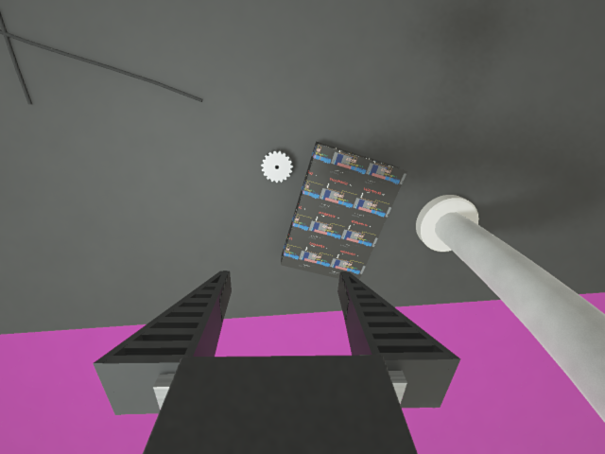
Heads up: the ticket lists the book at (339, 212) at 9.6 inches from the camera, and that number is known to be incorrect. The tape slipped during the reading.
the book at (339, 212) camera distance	15.5 inches.
